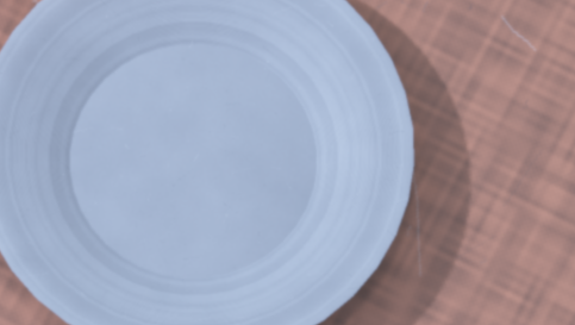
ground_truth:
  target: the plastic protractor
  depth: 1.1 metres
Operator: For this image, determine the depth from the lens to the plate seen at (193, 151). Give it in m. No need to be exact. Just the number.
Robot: 1.5
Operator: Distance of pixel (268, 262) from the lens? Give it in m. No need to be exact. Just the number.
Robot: 1.5
